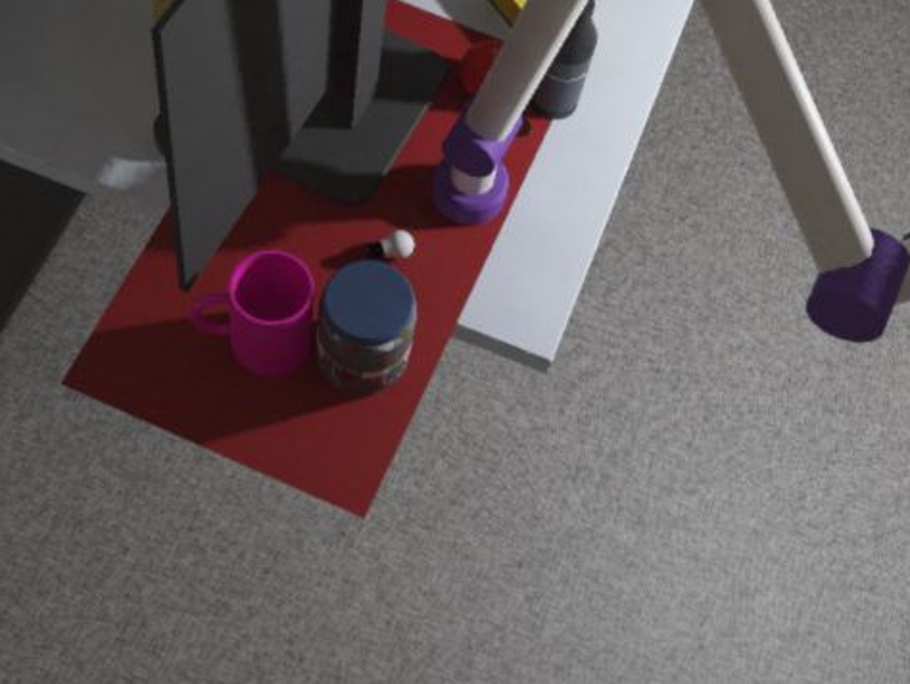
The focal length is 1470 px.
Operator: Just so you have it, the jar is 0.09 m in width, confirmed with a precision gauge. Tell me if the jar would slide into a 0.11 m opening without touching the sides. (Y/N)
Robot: Y
